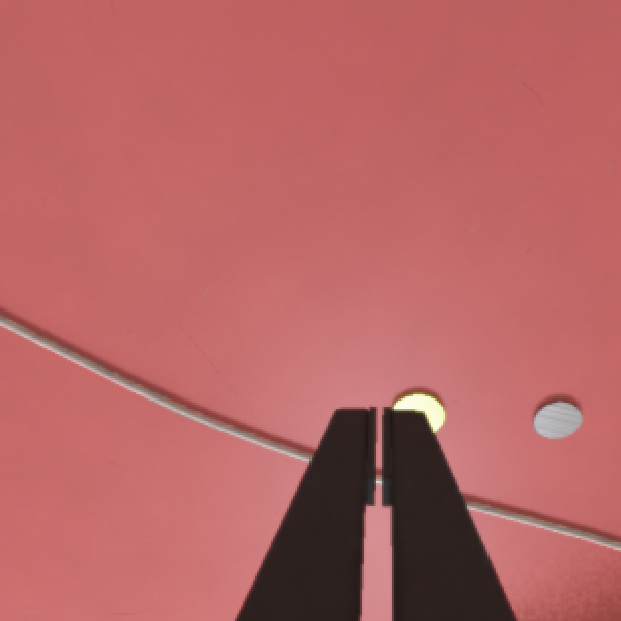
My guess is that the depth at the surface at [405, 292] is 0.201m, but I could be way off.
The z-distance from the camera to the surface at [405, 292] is 0.161m.
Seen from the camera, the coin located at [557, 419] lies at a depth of 0.175m.
